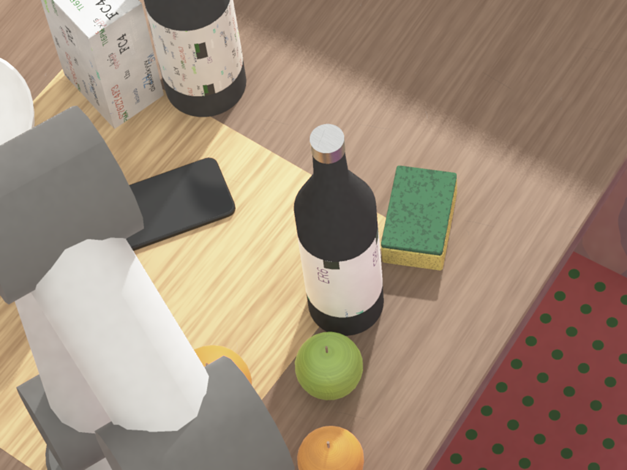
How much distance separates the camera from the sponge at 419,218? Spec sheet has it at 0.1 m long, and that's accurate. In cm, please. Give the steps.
Real span ≈ 10.0 cm (your figure)
Edges: (409, 266), (428, 169)
Apparent span = sqrt((428 - 409)^2 + (266 - 169)^2) = 99 px
Focal length ≈ 1940 px
Depth = focal length * real span / apparent span = 1940 * 10.0 / 99 = 196.0 cm
